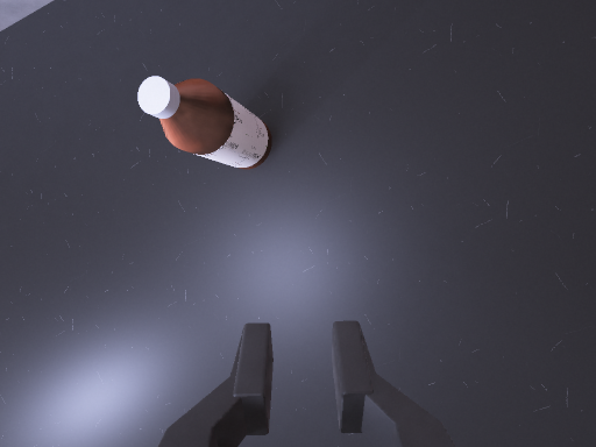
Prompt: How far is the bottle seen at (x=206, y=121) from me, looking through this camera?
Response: 12.3 inches

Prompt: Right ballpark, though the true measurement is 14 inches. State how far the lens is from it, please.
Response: 14 inches

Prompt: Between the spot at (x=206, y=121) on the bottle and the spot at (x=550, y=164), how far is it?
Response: 15.7 inches

